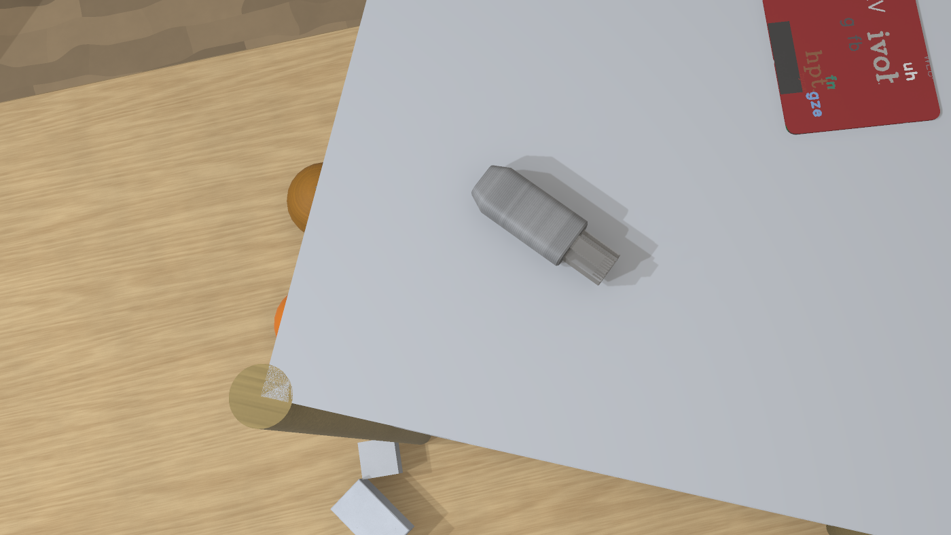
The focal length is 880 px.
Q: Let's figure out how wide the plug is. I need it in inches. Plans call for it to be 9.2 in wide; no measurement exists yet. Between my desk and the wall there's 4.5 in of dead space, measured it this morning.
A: 0.7 in
